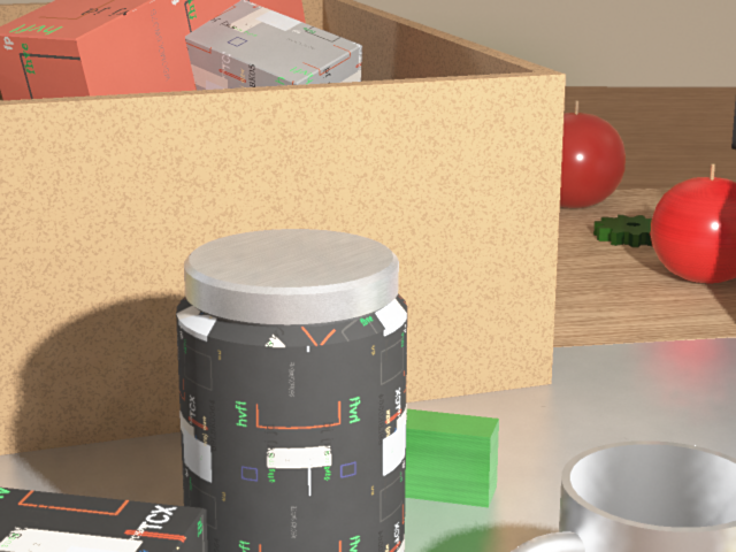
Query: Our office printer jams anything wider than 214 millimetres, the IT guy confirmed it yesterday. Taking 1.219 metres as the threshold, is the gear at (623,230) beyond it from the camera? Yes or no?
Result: no
